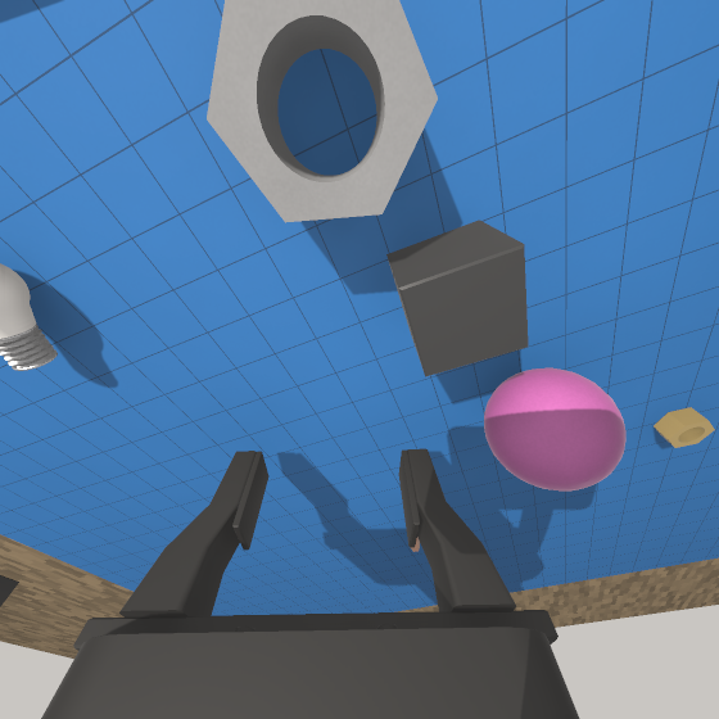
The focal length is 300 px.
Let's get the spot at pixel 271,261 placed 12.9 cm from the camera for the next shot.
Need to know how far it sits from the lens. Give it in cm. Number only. 9.3
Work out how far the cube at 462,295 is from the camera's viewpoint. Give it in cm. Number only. 7.1
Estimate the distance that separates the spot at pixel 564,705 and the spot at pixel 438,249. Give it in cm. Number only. 10.4
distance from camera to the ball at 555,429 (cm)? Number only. 9
